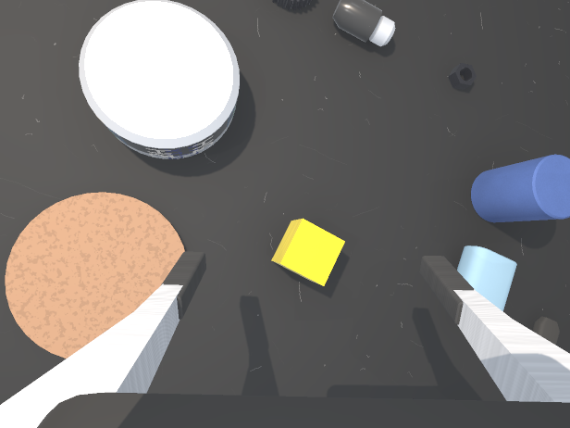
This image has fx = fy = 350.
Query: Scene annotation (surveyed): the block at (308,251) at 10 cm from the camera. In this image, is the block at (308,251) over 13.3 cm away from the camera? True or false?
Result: false
